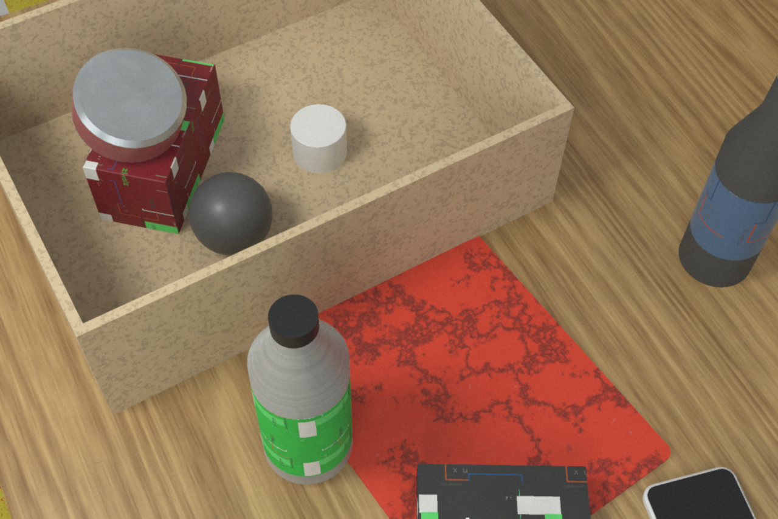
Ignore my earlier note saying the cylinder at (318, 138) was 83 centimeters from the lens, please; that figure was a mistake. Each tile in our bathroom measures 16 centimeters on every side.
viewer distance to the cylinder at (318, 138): 91 centimeters
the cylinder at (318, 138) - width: 5 centimeters
